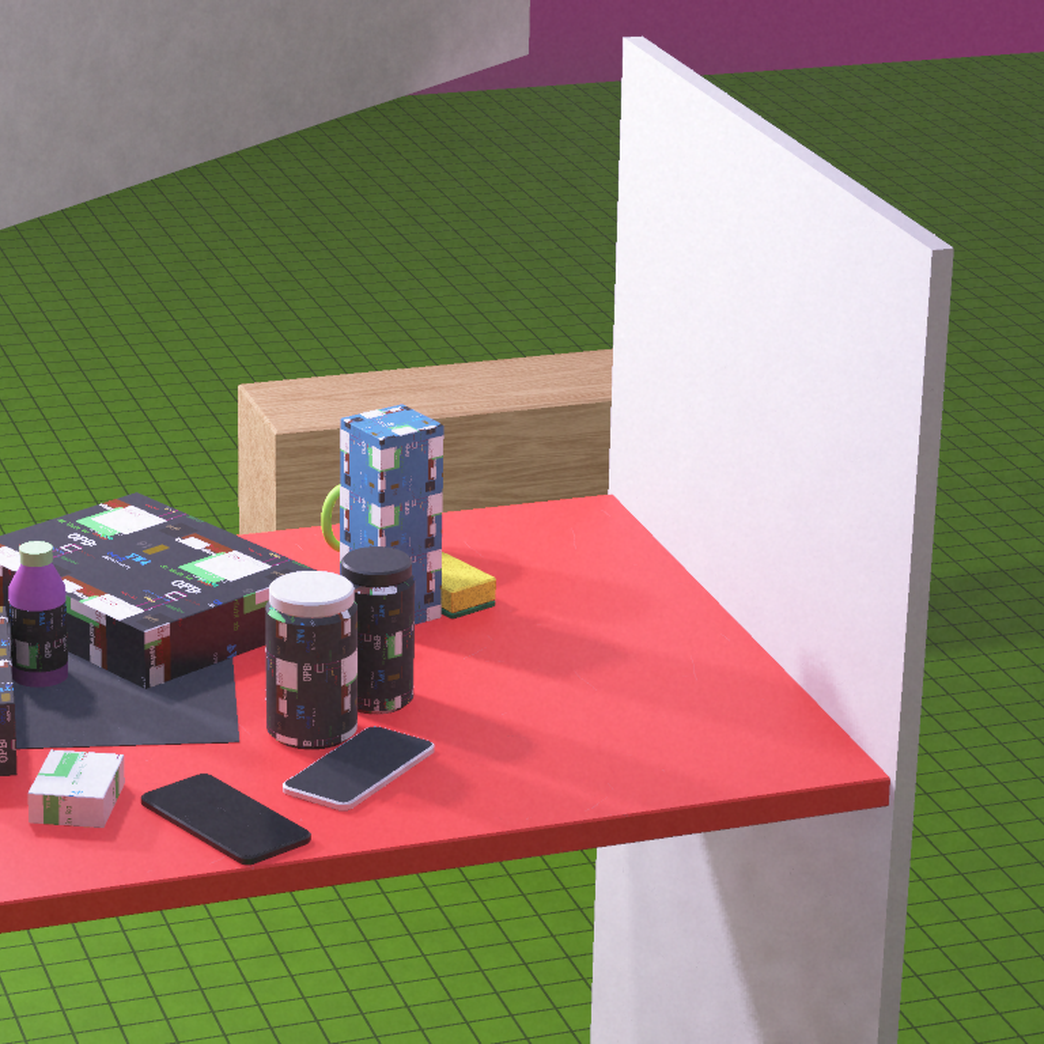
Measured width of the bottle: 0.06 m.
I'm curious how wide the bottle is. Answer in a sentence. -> In reality, the bottle is 0.06 m wide.
